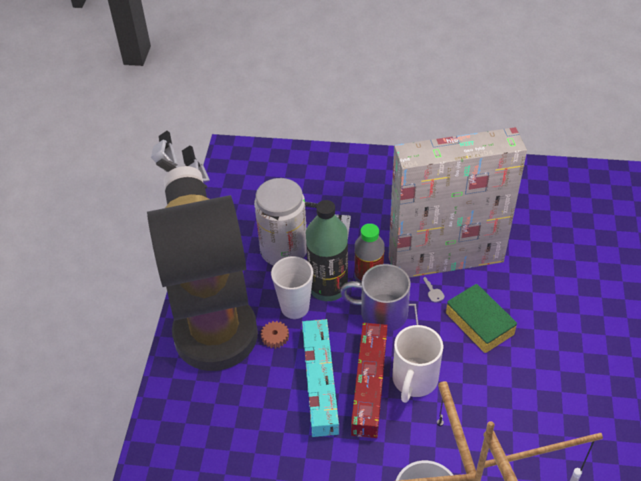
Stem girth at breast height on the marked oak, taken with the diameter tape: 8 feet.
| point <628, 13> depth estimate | 11 feet. |
